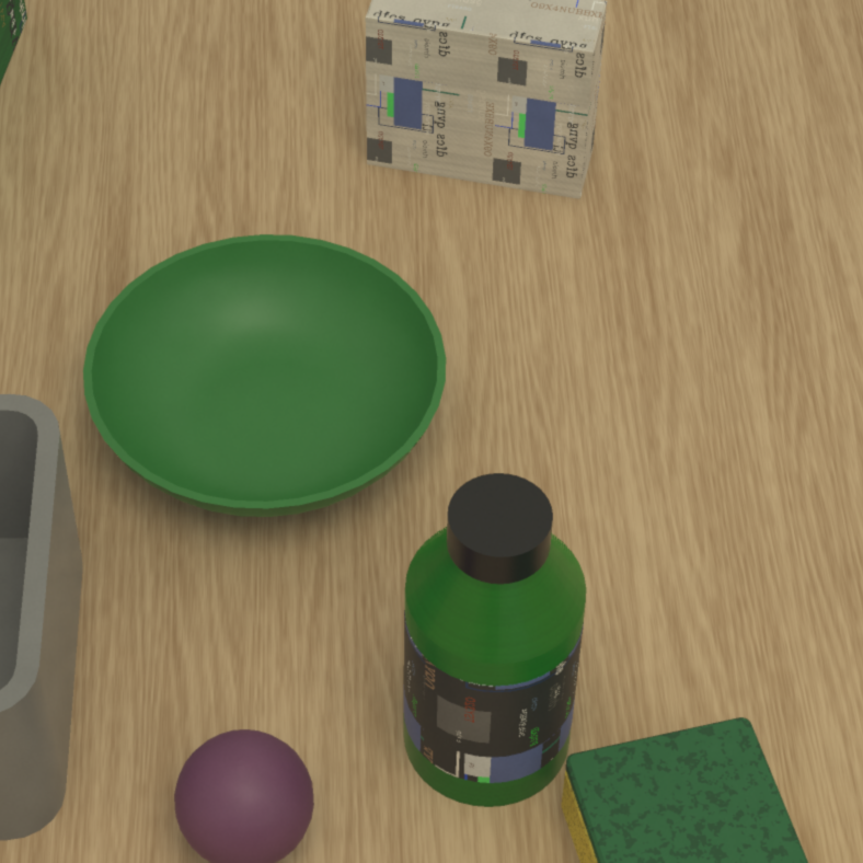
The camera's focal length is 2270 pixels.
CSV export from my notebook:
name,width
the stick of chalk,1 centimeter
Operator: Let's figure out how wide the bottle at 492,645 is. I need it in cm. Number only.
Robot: 5.2
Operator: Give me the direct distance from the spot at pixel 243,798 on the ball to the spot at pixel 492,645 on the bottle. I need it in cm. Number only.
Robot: 8.9
